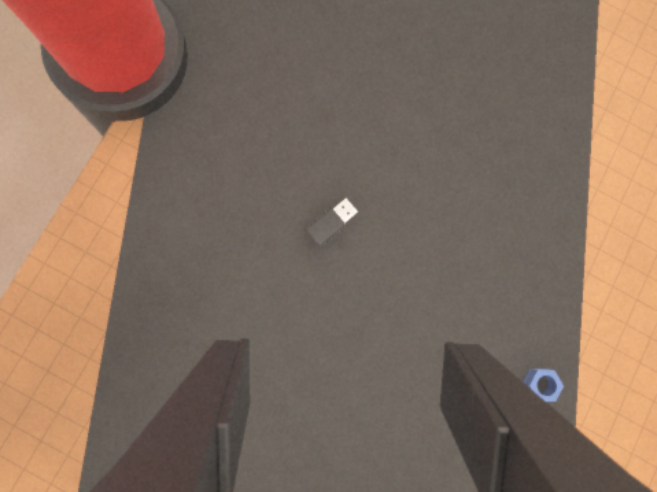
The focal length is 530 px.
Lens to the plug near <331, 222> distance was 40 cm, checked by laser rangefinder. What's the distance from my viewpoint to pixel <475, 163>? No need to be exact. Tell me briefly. The camera is 43 cm from pixel <475, 163>.
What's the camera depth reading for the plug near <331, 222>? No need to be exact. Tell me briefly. Using the given value, 40 cm.
